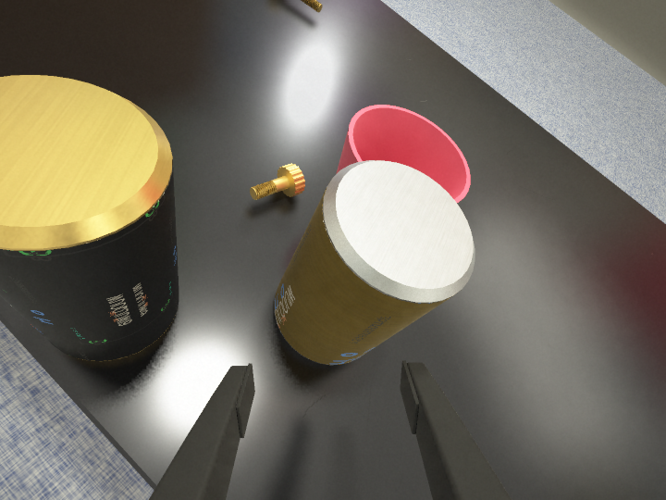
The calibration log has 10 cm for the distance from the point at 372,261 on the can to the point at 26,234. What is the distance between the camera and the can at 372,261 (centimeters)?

13 cm

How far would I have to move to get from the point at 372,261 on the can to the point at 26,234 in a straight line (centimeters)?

10 cm

